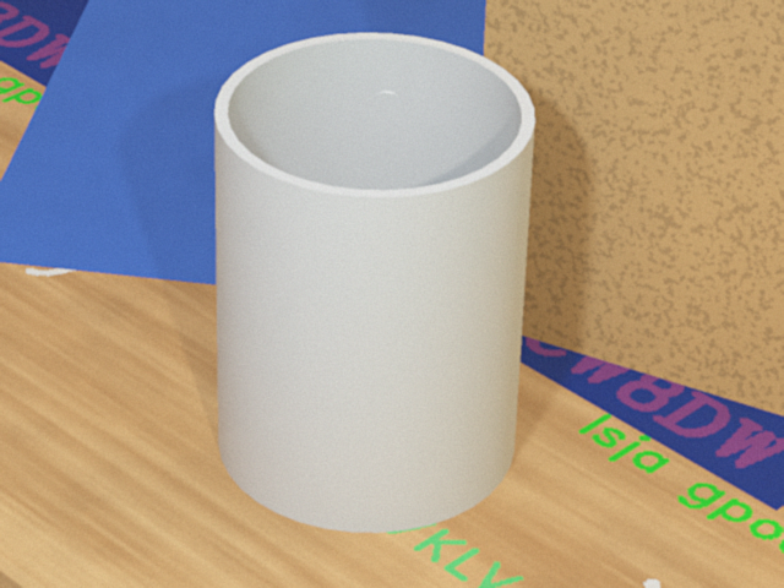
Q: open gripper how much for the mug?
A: 74 millimeters
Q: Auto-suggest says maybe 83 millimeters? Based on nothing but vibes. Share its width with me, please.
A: 74 millimeters
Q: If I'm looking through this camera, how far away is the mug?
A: 670 millimeters
